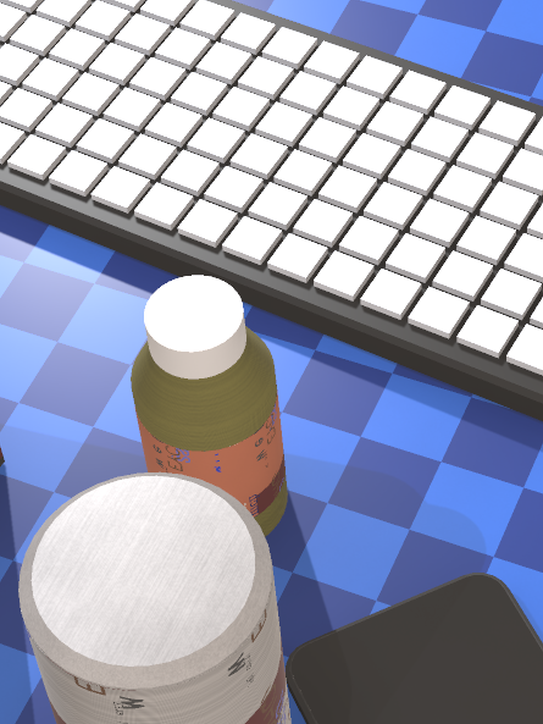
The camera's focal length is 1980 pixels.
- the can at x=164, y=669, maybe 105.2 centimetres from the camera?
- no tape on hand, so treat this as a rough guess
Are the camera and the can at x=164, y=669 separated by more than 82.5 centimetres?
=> no
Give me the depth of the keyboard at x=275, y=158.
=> 74.4 centimetres
